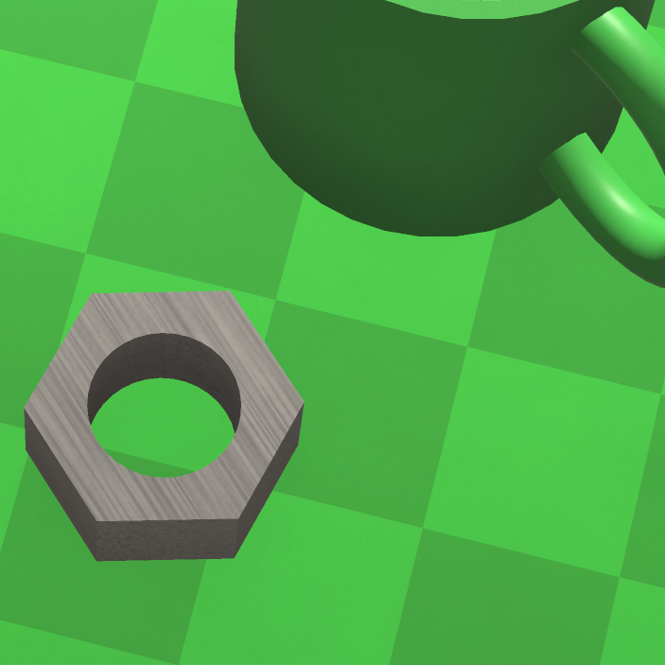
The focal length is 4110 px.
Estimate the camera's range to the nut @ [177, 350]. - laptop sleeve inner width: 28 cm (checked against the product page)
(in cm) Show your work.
Real size ≈ 4.4 cm
Edge pixels: (25, 428), (300, 423)
Apparent size = √((300 − 25)² + (428 − 423)²) = 275 px
Depth = focal length × real size / apparent size = 4110 × 4.4 / 275 = 65.8 cm
